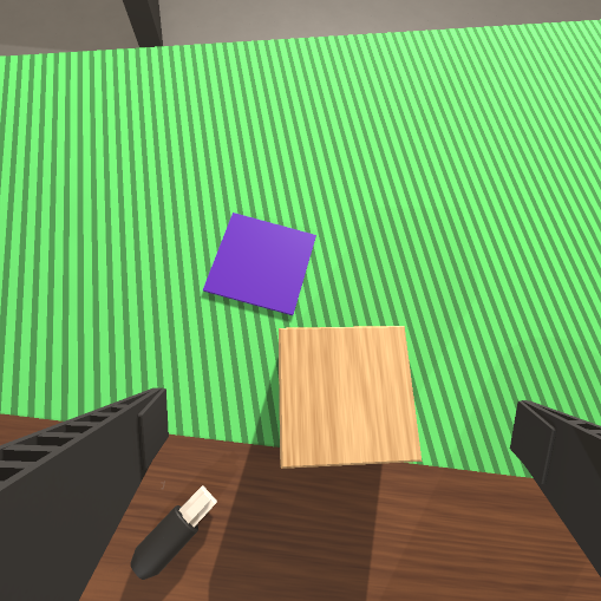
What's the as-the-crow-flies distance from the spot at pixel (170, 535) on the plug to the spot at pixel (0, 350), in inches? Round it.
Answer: It's about 6 inches.
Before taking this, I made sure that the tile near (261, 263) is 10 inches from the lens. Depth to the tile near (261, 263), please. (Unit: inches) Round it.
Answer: 10 inches from the camera.
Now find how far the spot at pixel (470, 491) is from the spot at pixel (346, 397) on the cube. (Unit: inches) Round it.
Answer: I get 5 inches.
